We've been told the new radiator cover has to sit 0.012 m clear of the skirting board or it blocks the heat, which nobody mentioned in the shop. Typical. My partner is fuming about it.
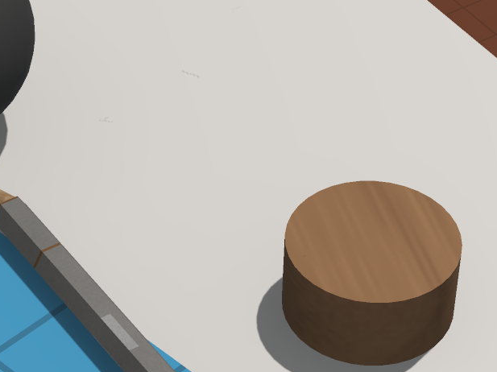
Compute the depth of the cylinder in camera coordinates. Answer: 0.499 m.
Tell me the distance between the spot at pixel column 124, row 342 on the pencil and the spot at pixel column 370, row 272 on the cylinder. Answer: 0.061 m.
